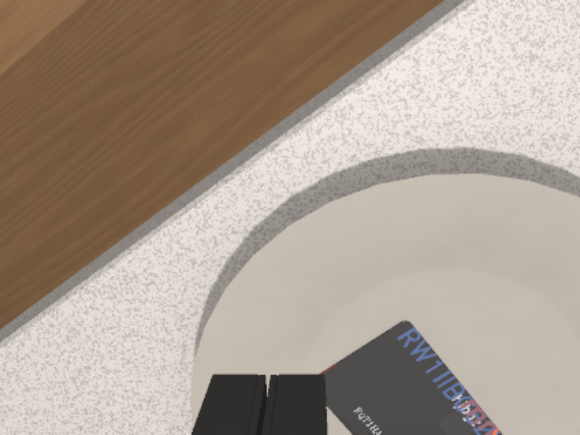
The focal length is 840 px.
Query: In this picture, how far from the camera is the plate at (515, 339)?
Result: 35.4 cm
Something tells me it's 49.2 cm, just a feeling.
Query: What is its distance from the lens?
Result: 35.4 cm
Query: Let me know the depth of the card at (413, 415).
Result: 37.1 cm
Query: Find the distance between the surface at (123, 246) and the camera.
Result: 36.6 cm
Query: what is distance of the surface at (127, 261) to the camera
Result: 35.6 cm
